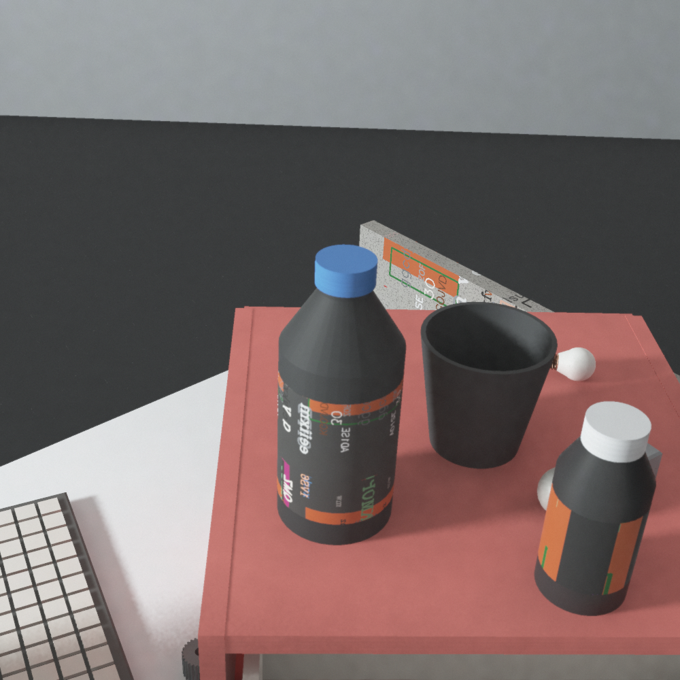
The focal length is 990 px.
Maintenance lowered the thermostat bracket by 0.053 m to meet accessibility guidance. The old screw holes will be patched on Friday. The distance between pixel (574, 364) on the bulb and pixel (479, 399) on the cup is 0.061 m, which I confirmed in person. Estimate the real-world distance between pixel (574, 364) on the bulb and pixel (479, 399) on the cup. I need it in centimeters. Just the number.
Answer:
6.1
